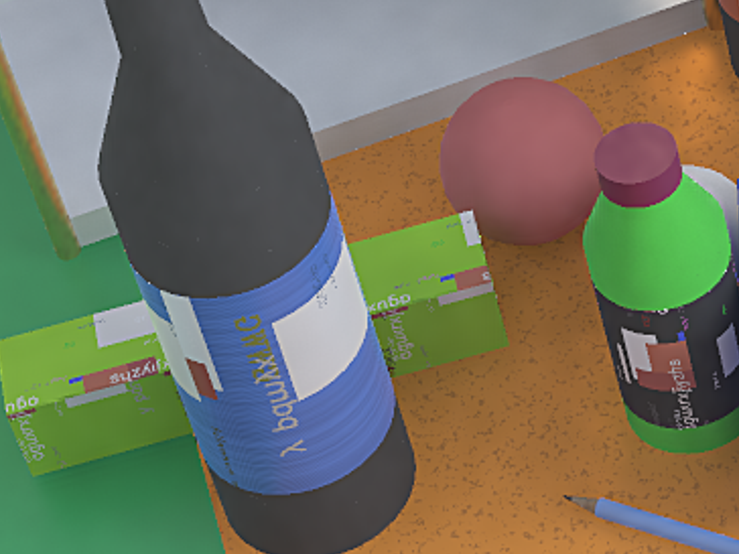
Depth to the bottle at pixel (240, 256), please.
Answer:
1.38 m
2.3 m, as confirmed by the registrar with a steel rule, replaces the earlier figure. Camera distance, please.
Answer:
2.3 m
